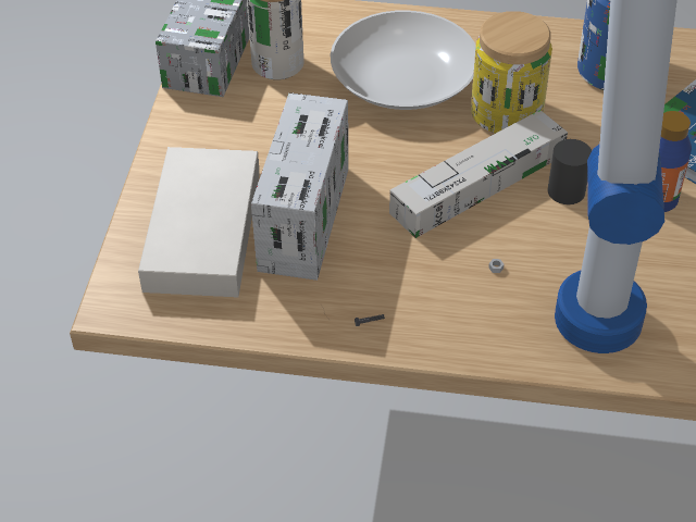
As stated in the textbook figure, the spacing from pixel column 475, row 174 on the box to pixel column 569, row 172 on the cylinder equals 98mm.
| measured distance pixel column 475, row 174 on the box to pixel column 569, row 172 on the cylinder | 98mm. |
